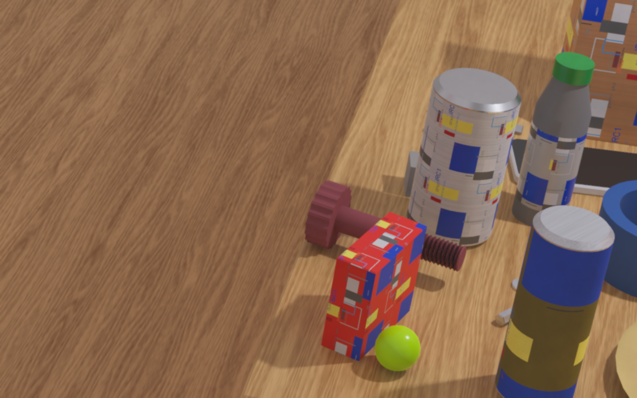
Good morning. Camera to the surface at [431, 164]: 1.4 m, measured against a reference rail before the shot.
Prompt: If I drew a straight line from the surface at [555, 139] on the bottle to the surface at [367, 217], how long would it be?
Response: 0.16 m

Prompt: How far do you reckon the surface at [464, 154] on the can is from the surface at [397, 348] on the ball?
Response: 0.19 m

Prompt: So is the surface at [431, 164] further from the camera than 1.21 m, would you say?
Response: yes

